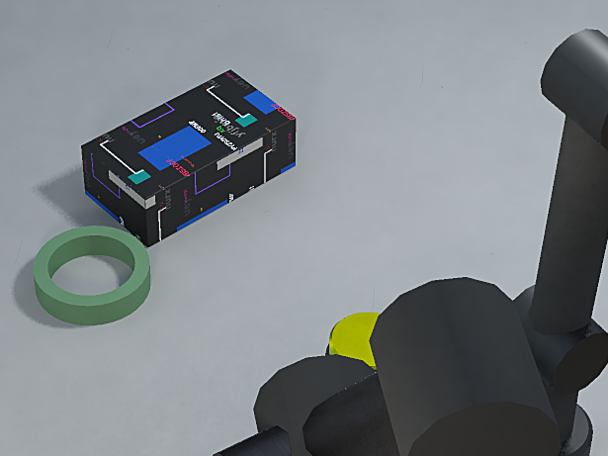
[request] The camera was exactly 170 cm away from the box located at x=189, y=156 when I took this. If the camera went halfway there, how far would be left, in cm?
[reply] It works out to 85 cm.
